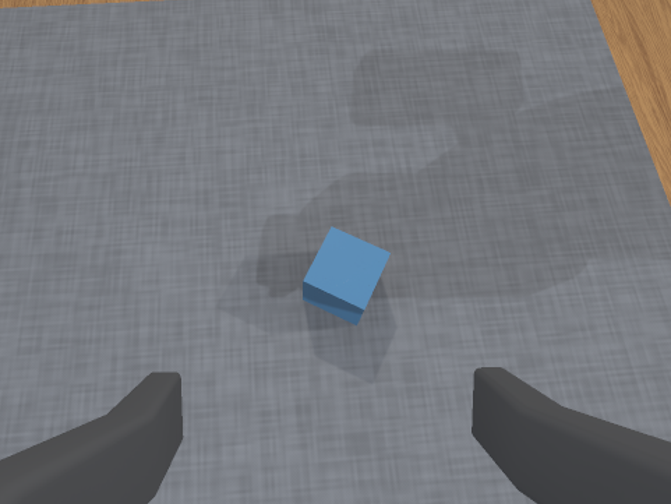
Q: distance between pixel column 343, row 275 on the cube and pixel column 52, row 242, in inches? 6.5 in
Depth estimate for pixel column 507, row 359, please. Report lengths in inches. 9.8 in
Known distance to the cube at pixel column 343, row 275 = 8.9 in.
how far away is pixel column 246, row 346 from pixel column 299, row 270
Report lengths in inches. 2 in
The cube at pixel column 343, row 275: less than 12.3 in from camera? yes
